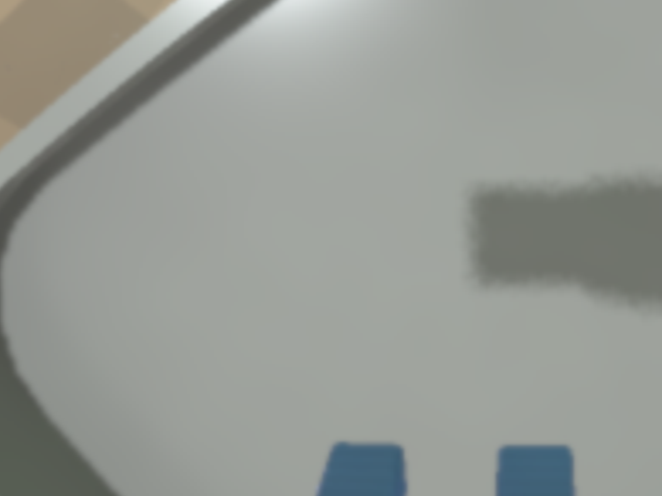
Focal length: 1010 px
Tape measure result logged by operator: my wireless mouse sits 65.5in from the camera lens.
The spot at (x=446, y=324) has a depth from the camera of 10.3in.
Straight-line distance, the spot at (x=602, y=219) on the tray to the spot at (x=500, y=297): 1.3in.
